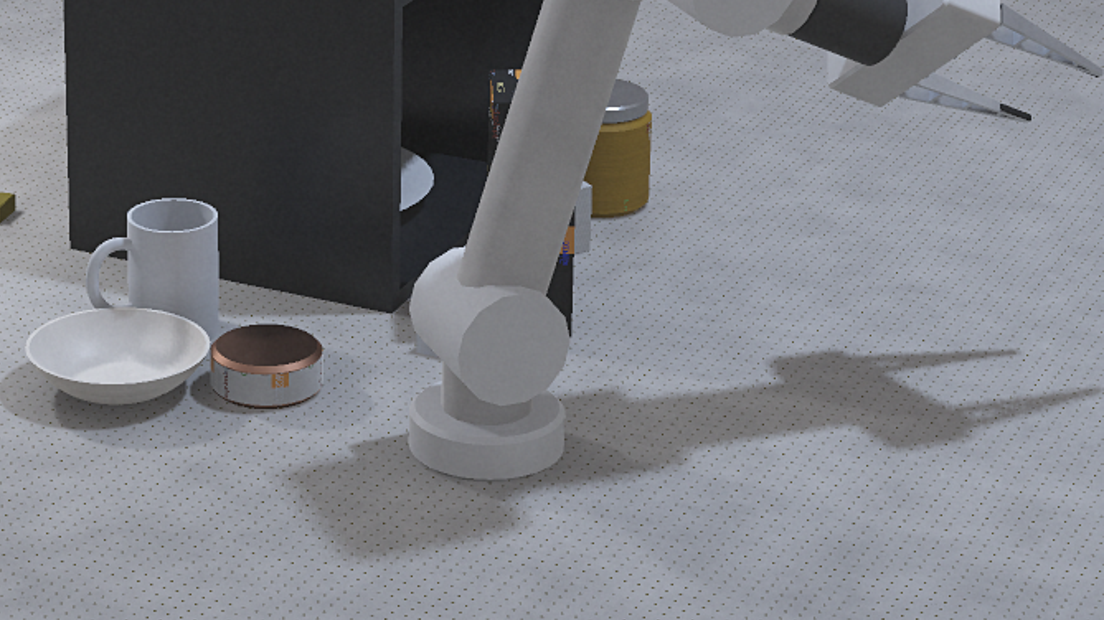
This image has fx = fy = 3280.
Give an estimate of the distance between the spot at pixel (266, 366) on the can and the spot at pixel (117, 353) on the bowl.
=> 0.14 m
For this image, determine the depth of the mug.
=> 2.52 m
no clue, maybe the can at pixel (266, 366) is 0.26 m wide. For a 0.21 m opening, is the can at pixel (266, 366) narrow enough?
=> yes
